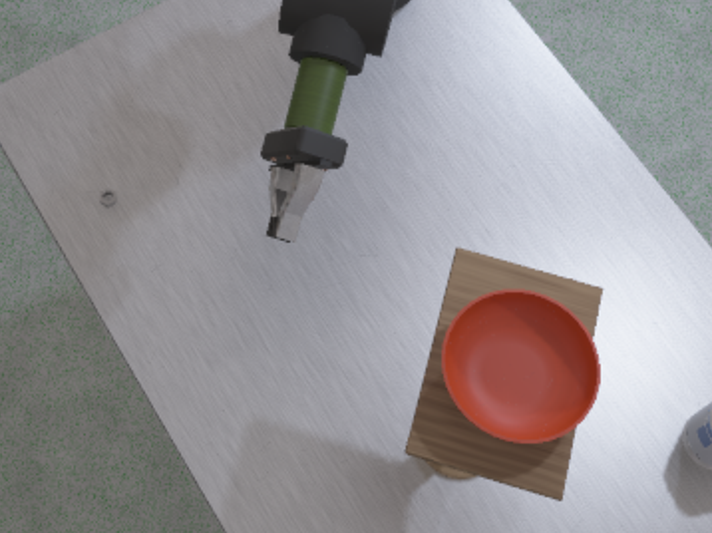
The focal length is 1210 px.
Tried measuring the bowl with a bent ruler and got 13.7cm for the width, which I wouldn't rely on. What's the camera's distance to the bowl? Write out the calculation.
Actual span ≈ 13.8 cm
Endpoints: (442, 365), (599, 365)
Span in the image = 599 − 442 = 157 px
Depth = focal length × actual span / span in the image = 1210 × 13.8 / 157 = 106.4 cm
